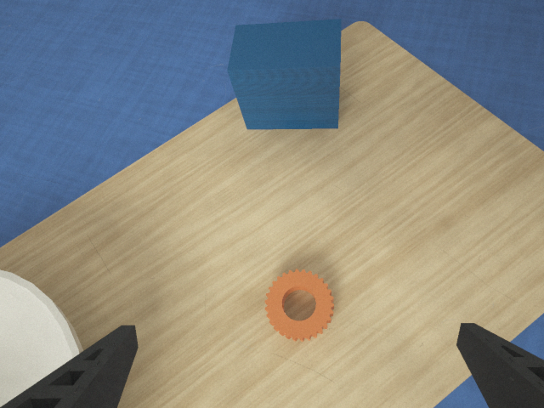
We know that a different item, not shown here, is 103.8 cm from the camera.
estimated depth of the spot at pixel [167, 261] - 19.9 cm
